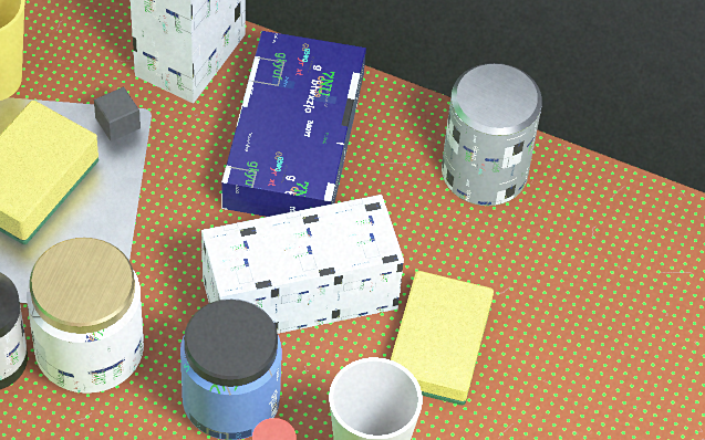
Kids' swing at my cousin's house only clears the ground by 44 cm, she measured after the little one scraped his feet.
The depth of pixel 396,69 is 229 cm.
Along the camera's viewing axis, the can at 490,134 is 176 cm out.
